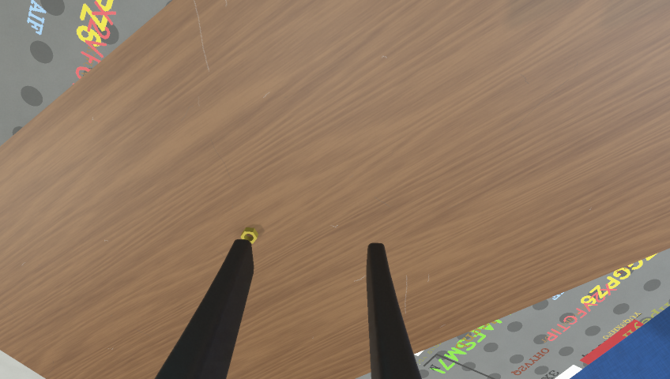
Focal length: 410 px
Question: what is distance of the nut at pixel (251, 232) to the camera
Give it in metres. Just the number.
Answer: 0.271

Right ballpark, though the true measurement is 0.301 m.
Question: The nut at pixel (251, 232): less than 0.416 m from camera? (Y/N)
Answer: Y.

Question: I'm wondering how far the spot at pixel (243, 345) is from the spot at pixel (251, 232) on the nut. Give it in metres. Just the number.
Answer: 0.131

